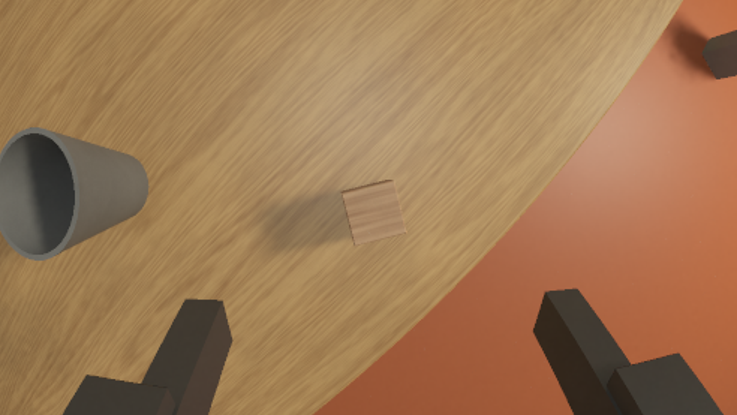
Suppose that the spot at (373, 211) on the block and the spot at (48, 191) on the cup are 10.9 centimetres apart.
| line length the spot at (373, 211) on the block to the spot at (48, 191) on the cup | 10.9 centimetres. |
